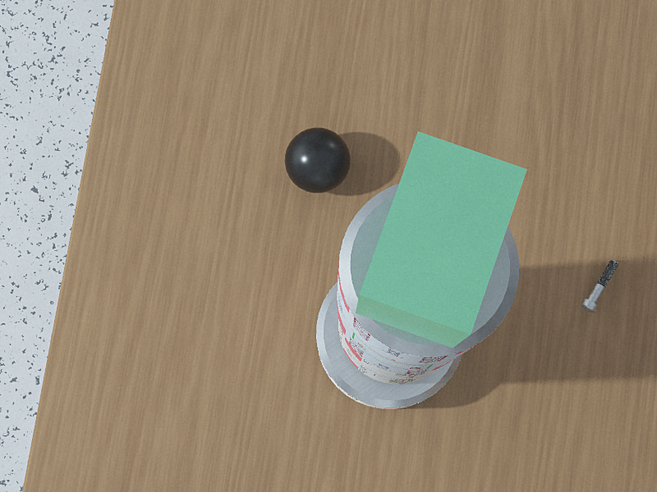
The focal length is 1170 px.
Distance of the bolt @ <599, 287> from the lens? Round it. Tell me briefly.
The camera is separated from the bolt @ <599, 287> by 70 cm.
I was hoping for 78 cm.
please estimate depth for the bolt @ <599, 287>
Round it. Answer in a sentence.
The range from the camera to the bolt @ <599, 287> is 70 cm.
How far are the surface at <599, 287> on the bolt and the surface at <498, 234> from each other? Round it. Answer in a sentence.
The segment joining the surface at <599, 287> on the bolt and the surface at <498, 234> has a length of 34 cm.
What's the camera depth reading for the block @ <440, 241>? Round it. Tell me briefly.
The camera depth at the block @ <440, 241> is 37 cm.
